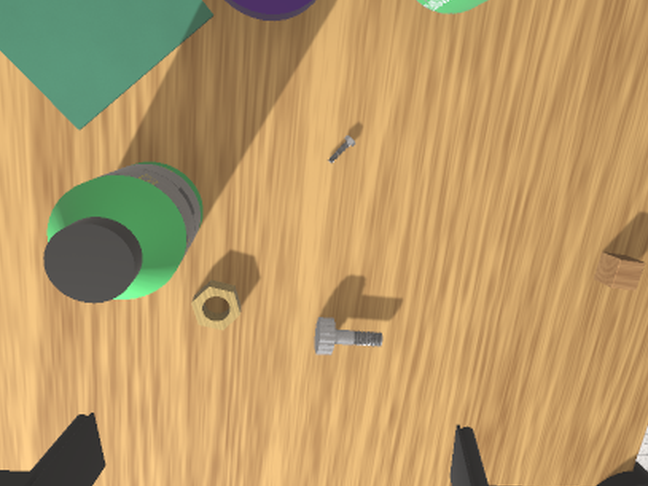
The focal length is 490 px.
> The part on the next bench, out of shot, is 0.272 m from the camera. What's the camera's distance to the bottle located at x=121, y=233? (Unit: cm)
19.1 cm
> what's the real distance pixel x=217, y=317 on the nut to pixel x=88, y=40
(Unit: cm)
16.4 cm
